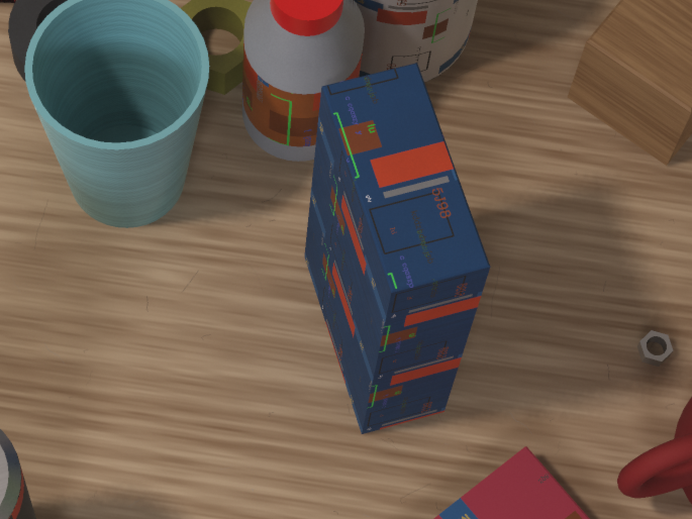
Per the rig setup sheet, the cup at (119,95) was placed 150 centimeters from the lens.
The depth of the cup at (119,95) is 150 centimeters.
